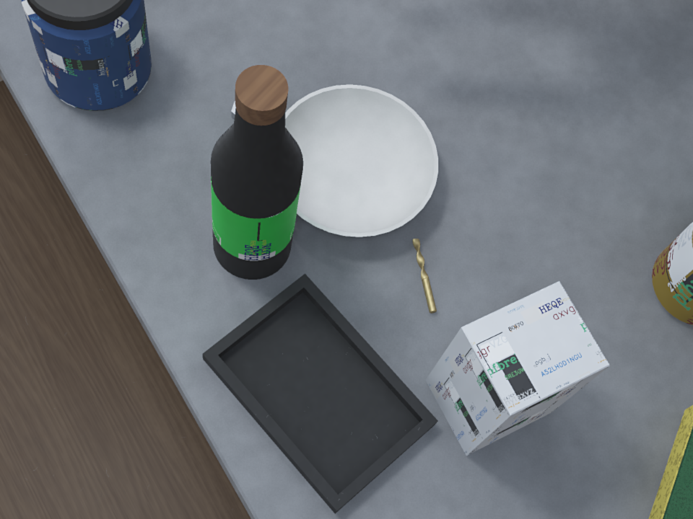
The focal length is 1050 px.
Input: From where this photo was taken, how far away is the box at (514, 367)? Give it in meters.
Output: Roughly 0.653 m.
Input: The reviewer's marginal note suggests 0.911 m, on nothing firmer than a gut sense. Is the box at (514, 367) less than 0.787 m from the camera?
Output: Yes.
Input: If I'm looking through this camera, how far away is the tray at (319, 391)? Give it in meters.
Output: The tray at (319, 391) sits about 0.764 m away.
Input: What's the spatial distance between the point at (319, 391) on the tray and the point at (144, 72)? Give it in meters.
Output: Estimated: 0.286 m.
